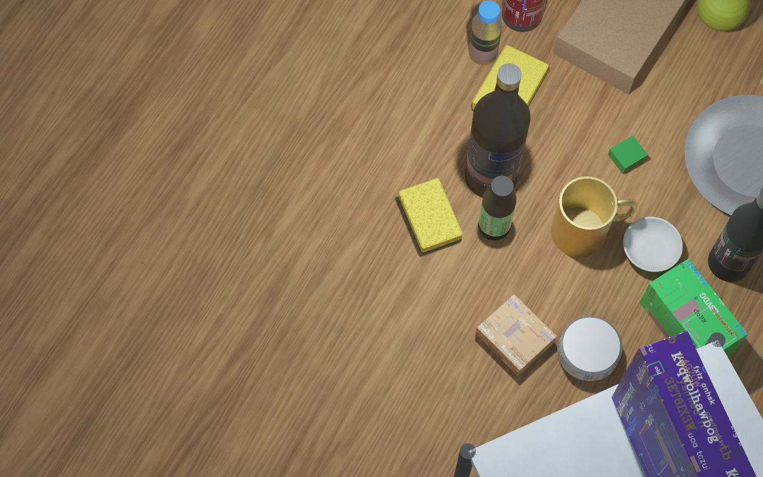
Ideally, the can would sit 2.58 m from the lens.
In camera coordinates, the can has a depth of 1.92 m.
